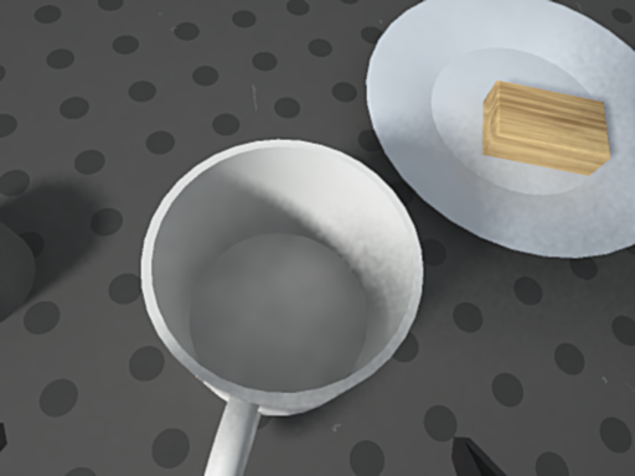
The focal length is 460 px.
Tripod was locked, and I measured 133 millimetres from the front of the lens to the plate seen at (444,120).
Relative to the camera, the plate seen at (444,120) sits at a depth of 133 millimetres.
